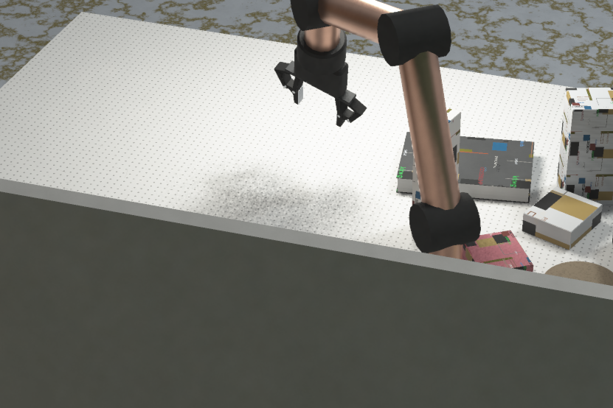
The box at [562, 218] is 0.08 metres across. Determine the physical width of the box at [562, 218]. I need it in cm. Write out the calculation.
Actual span ~ 8.0 cm (from the question)
Answer: 8.0 cm
